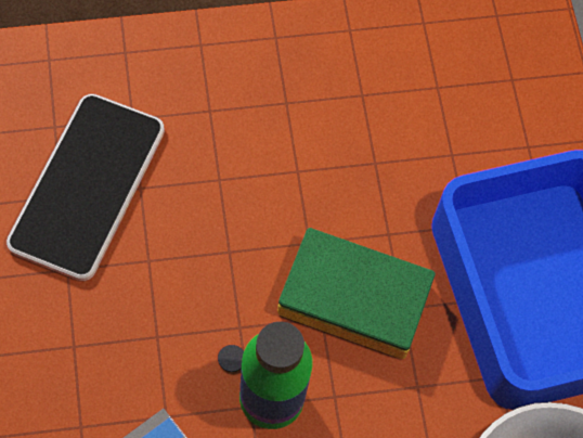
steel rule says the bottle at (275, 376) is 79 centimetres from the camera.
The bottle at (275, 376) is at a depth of 79 centimetres.
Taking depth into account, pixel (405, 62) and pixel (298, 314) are 23.8 centimetres apart.
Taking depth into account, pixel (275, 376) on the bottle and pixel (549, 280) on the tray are 25.1 centimetres apart.
